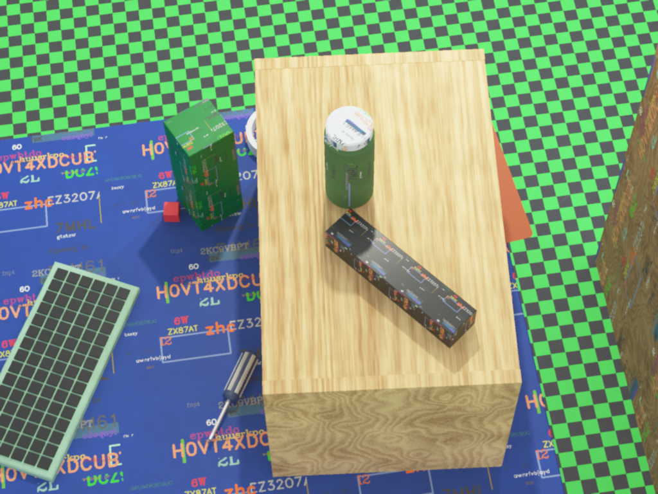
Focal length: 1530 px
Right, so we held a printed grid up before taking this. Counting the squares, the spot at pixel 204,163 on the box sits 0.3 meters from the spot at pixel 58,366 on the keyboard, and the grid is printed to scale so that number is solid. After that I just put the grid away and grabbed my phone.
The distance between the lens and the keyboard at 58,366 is 1.8 meters.
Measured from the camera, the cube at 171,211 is 1.9 meters away.
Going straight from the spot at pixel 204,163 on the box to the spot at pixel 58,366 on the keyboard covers 0.3 meters.
